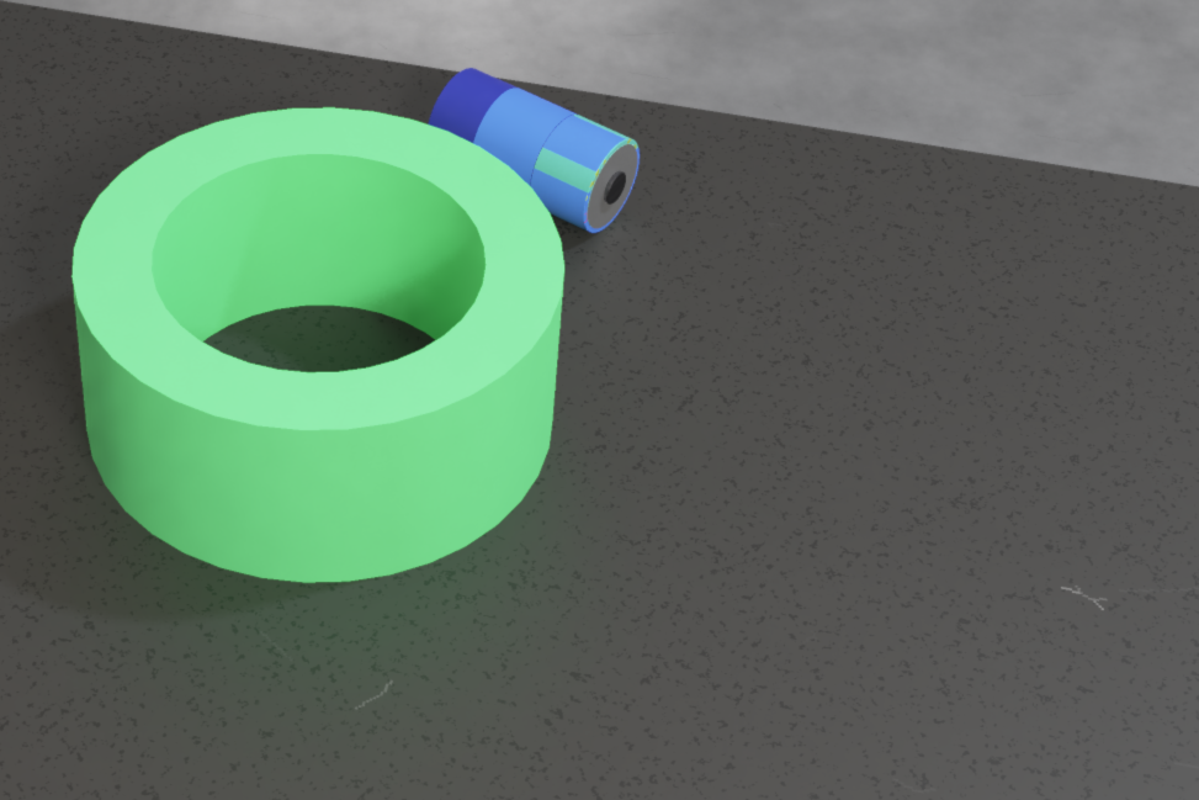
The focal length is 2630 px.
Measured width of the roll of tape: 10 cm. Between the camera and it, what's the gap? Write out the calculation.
Actual span = 10.0 cm, as given
Edges: (79, 345), (557, 345)
Apparent span = 557 - 79 = 478 px
Distance from the camera = focal length * actual span / apparent span = 2630 * 10.0 / 478 = 55.0 cm
